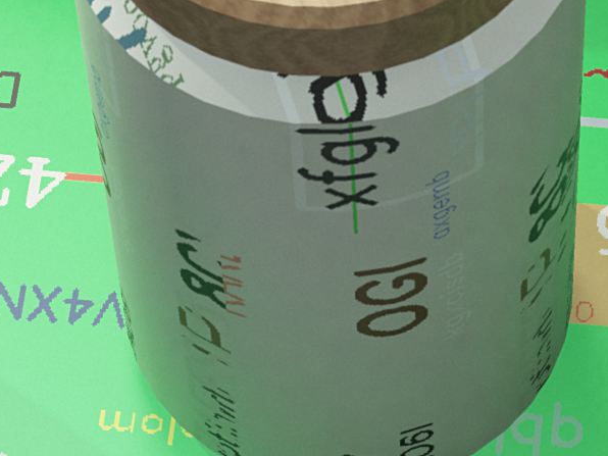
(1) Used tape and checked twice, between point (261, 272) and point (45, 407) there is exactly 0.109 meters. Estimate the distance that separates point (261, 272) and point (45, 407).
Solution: 0.109 meters
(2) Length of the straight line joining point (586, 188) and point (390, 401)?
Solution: roughly 0.095 meters
